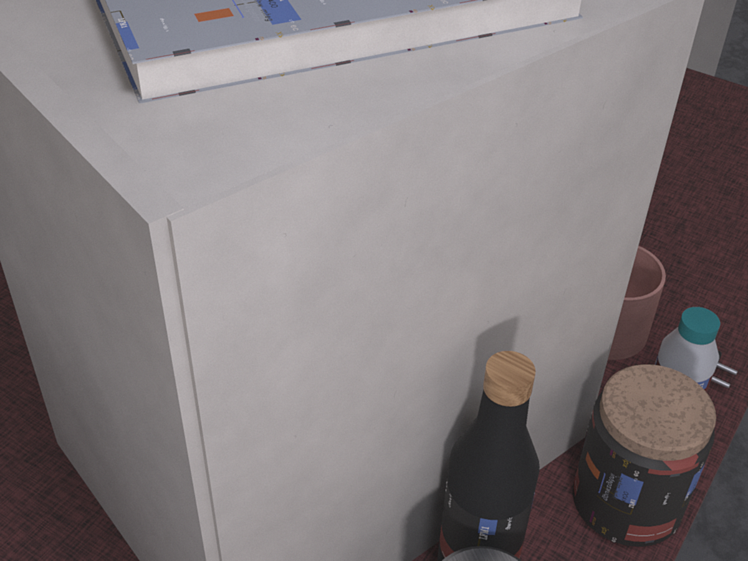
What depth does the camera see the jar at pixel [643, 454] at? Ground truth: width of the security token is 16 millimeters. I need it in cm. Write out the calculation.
Real span ≈ 8.5 cm
Endpoints: (587, 433), (699, 477)
Span in pixels = sqrt((699 - 587)^2 + (477 - 433)^2) = 120 px
Focal length ≈ 1000 px
Distance from the camera = focal length * real span / span in pixels = 1000 * 8.5 / 120 = 70.8 cm
